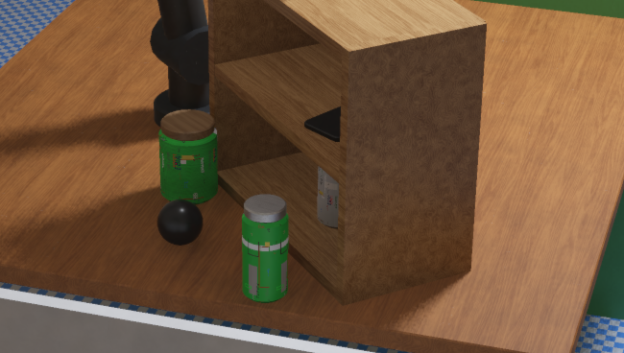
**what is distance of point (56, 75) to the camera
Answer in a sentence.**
The depth is 3 m.

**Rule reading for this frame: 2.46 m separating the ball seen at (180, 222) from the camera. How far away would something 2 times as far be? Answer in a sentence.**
It works out to 4.92 m.

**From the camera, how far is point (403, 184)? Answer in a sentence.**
The depth is 2.33 m.

